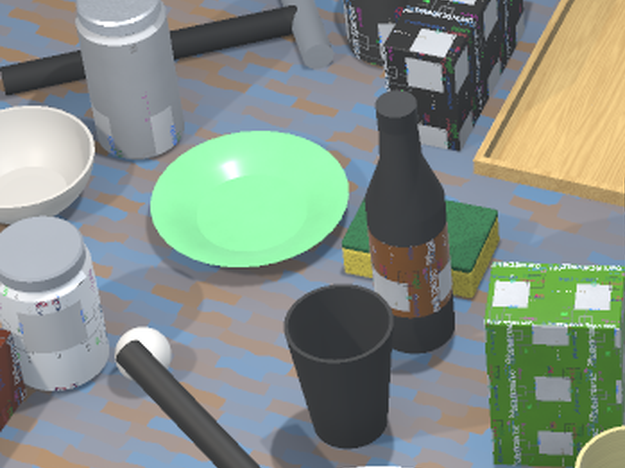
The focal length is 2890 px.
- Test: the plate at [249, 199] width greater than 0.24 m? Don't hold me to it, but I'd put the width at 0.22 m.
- no
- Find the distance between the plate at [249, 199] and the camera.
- 2.36 m
